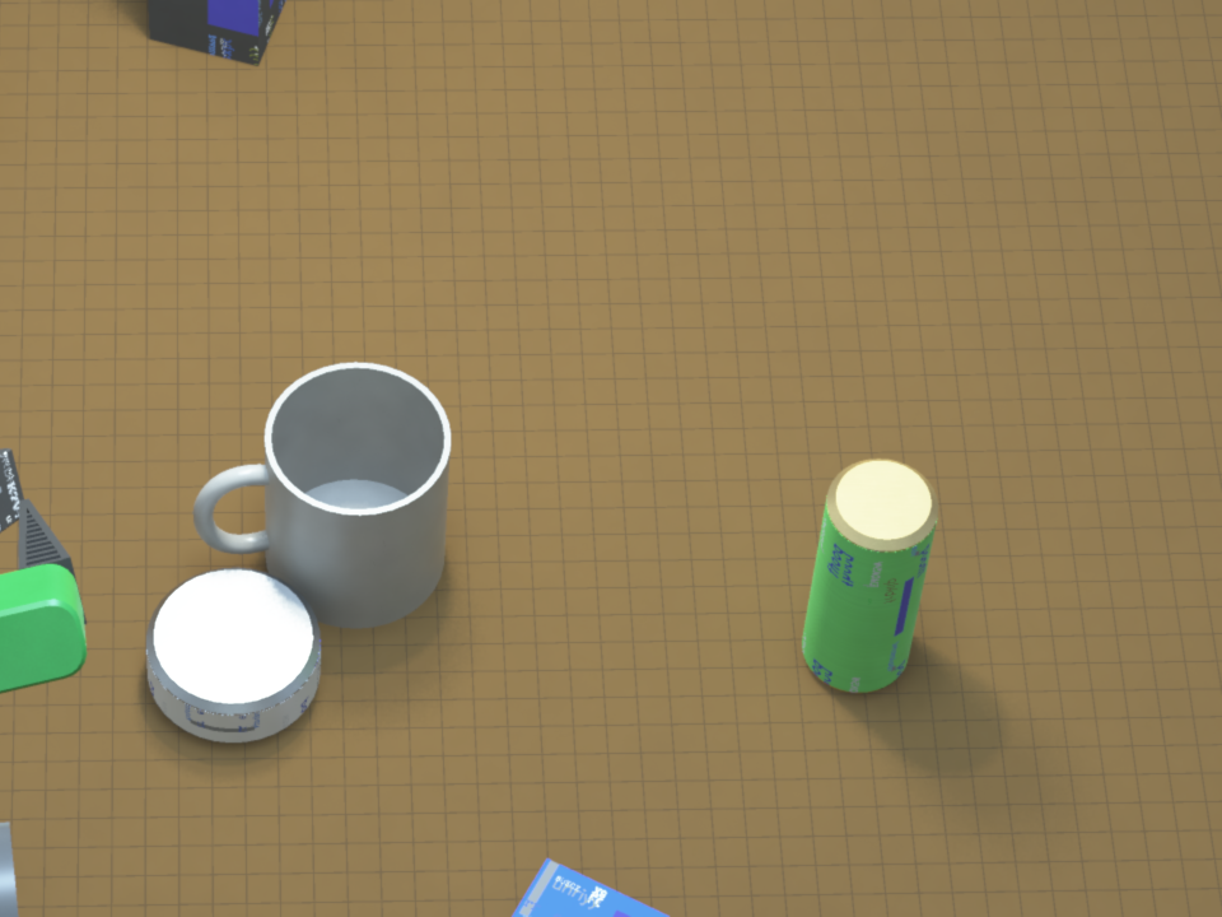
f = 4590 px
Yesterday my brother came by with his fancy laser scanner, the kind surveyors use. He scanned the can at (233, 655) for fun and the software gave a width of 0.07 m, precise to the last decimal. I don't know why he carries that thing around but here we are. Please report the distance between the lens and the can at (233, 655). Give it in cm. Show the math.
True size ≈ 7.0 cm (your figure)
Opposite edges: (147, 655), (320, 655)
Size in pixels = 320 - 147 = 173 px
Distance = focal length · true size / size in pixels = 4590 · 7.0 / 173 = 185.7 cm
